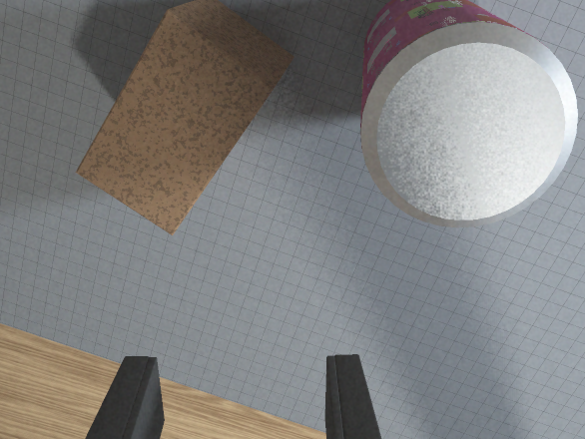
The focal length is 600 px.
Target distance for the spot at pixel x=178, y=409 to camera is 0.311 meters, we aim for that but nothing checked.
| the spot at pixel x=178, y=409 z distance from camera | 0.374 meters |
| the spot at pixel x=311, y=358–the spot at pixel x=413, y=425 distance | 0.076 meters |
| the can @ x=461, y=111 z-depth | 0.145 meters |
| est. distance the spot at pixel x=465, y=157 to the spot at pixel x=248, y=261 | 0.191 meters |
